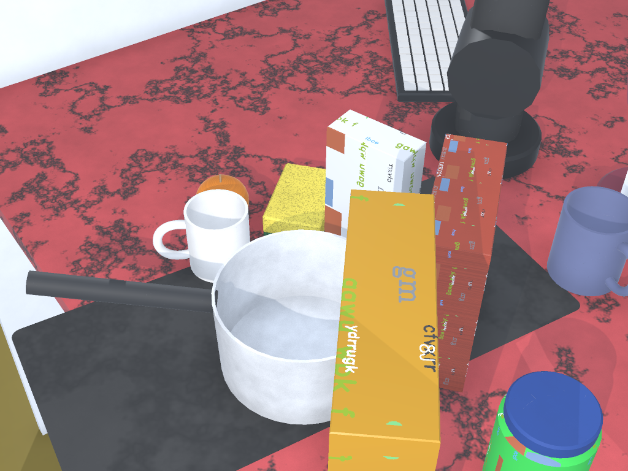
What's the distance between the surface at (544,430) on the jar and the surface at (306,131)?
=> 59.4 centimetres
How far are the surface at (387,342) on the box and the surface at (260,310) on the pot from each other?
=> 41.2 centimetres
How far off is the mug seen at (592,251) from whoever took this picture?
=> 87.1 centimetres
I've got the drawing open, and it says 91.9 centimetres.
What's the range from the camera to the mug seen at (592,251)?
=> 91.9 centimetres
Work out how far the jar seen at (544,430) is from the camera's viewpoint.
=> 68.4 centimetres
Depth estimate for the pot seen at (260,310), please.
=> 93.7 centimetres
